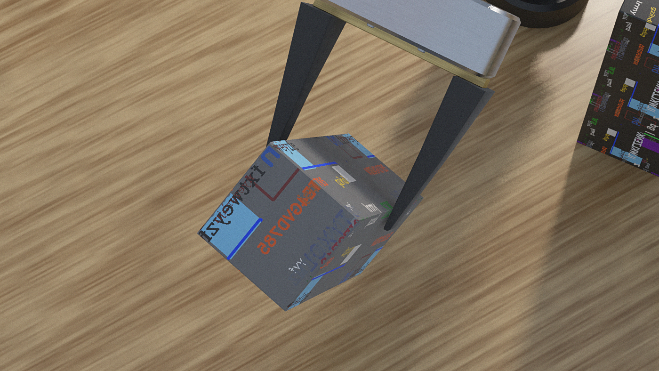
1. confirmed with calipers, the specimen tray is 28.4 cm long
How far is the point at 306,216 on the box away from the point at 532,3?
~44.4 cm.
